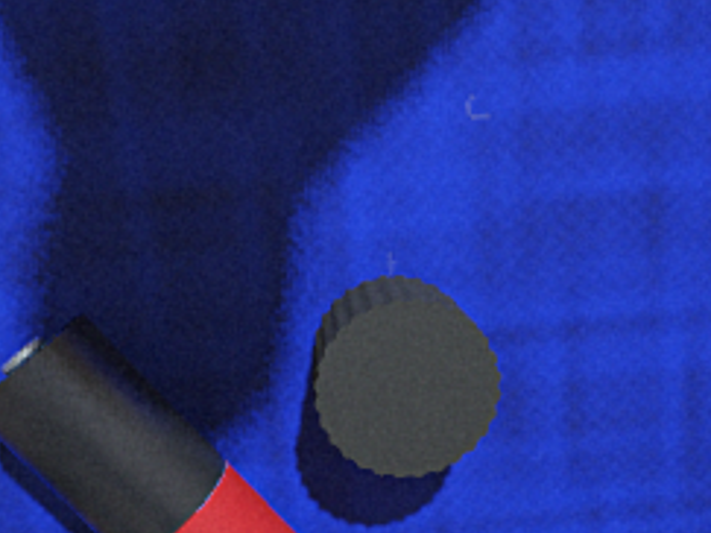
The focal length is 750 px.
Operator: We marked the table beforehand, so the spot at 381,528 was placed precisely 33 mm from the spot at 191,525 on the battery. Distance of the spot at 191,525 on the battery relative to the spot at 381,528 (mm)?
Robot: 33
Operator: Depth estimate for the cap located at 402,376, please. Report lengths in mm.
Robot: 92
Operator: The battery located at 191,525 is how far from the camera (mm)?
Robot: 91
